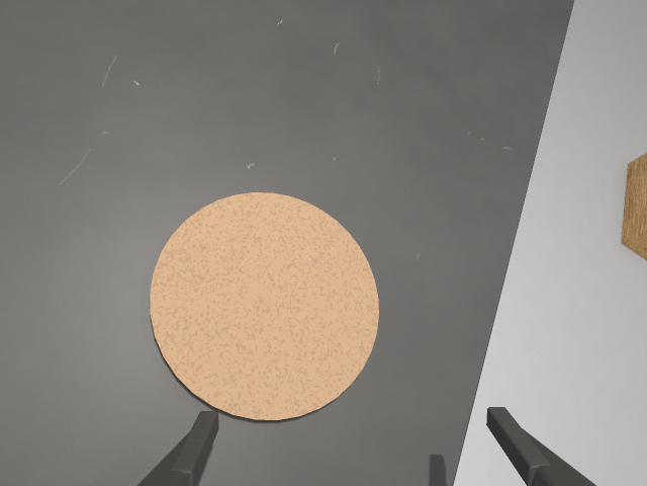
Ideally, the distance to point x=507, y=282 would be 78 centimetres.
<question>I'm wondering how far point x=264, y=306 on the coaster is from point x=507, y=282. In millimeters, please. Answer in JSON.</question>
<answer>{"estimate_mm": 1299}</answer>
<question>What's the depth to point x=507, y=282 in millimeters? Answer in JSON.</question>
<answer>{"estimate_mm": 1327}</answer>
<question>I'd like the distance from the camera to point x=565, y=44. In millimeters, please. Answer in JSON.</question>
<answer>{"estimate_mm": 2014}</answer>
